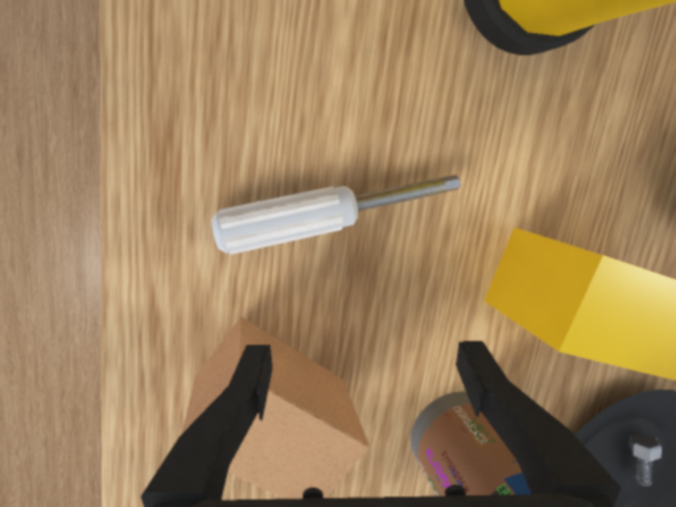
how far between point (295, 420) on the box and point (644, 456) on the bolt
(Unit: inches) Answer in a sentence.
The vector from point (295, 420) on the box to point (644, 456) on the bolt has a length of 12.1 inches.
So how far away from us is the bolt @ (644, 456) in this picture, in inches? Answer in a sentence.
The distance from the camera to the bolt @ (644, 456) is 13 inches.
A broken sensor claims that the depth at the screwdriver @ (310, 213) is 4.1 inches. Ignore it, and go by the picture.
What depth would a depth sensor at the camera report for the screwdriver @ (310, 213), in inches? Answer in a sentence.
The screwdriver @ (310, 213) is at a depth of 8.7 inches.
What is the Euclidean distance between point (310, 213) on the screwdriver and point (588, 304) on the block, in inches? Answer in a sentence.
Measured in 3D, the distance from point (310, 213) on the screwdriver to point (588, 304) on the block is 6 inches.
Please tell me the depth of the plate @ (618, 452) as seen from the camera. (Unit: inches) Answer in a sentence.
The distance from the camera to the plate @ (618, 452) is 13.7 inches.
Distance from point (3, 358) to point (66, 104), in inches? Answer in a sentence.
Measured point to point, point (66, 104) and point (3, 358) are 27.2 inches apart.
